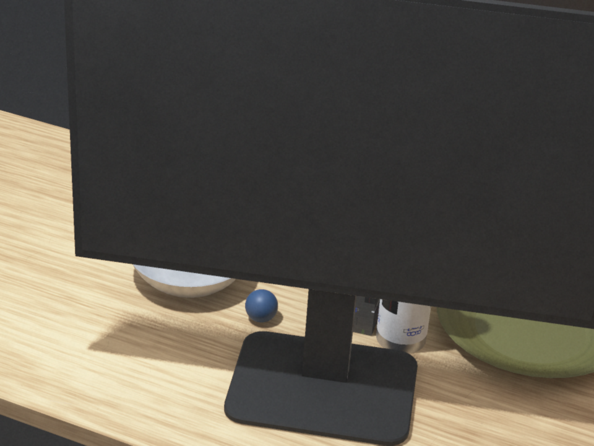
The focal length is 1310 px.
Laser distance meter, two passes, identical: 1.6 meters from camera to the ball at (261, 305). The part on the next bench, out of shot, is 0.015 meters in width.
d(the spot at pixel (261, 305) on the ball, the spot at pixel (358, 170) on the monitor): 0.3 meters
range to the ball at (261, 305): 1.6 meters
